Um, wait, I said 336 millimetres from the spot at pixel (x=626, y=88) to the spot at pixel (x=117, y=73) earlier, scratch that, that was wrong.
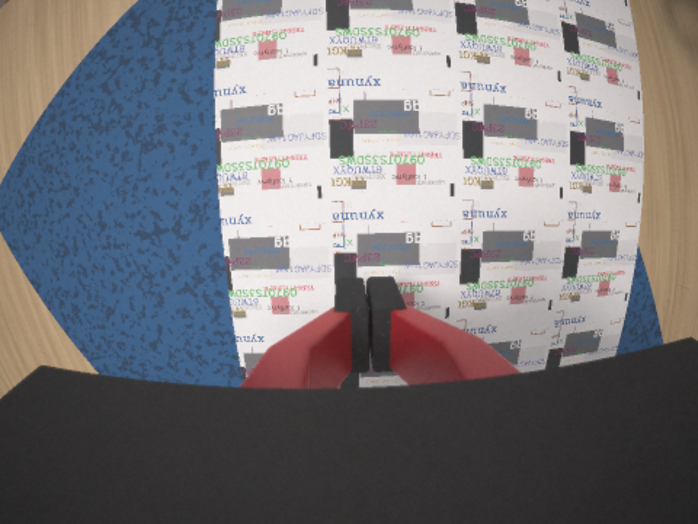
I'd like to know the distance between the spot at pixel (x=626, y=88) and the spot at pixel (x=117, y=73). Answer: ~248 millimetres.
